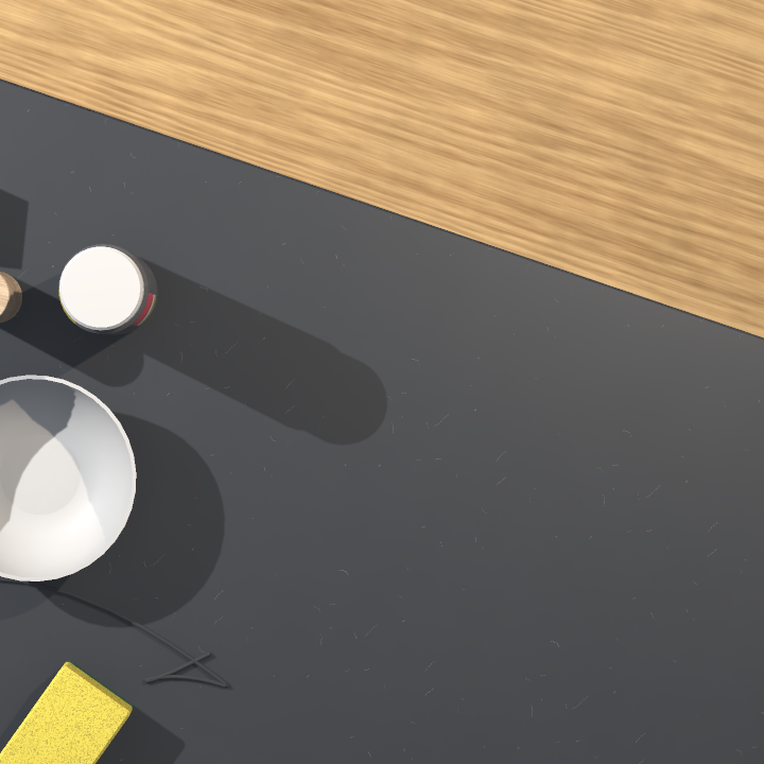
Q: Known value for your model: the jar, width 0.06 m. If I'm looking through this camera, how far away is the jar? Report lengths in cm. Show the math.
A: Real size ≈ 6.0 cm (as stated)
Edge pixels: (58, 289), (156, 289)
Apparent size = 156 - 58 = 98 px
Focal length ≈ 2210 px
Depth = focal length × real size / apparent size = 2210 × 6.0 / 98 = 135.3 cm
